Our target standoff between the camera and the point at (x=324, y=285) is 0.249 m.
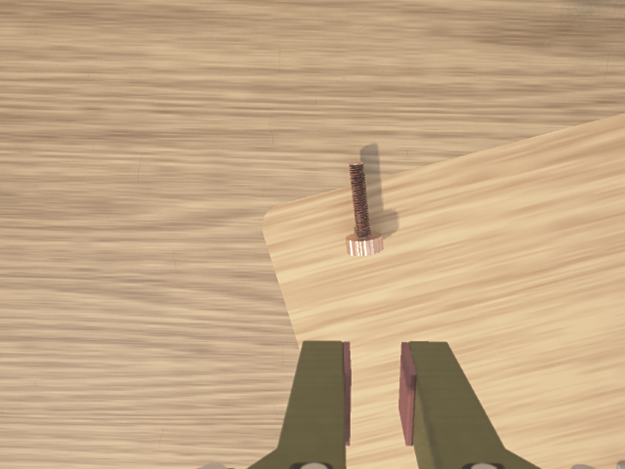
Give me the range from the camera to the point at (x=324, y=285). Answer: I'd estimate 0.297 m.
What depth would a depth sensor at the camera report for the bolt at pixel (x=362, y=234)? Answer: It's 0.275 m away.
